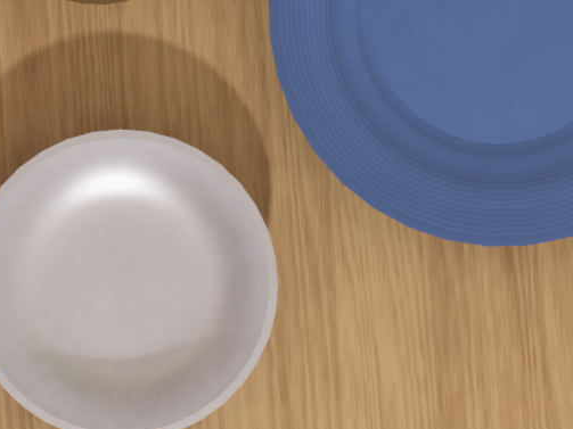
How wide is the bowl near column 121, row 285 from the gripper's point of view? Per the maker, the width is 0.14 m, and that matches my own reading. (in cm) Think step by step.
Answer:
True size ≈ 14.0 cm (as stated)
Answer: 14.0 cm
